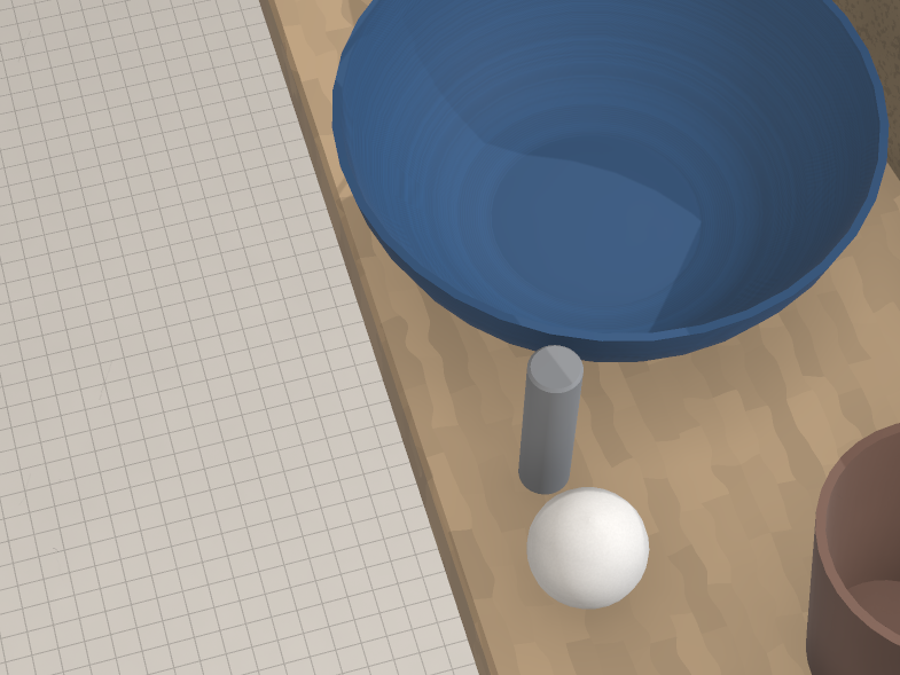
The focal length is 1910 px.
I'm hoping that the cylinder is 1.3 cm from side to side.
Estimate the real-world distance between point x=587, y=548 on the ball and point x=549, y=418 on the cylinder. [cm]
Roughly 4.3 cm in a straight line.

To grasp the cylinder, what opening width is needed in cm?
Roughly 1.7 cm.

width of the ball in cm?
3.9 cm

